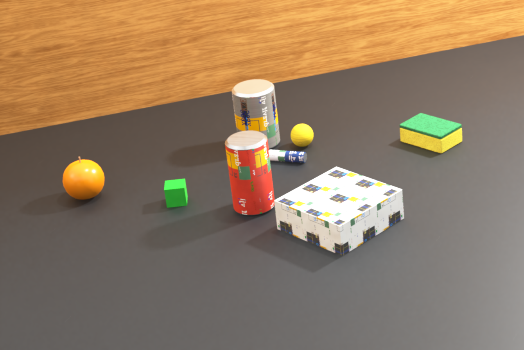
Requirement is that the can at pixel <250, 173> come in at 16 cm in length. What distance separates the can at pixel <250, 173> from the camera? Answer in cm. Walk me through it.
Actual size ~ 13.4 cm
Edge pixels: (244, 130), (255, 215)
Size in pixels = sqrt((255 - 244)**2 + (215 - 130)**2) = 86 px
Focal length ~ 1220 px
Depth = focal length * actual size / size in pixels = 1220 * 13.4 / 86 = 190.1 cm
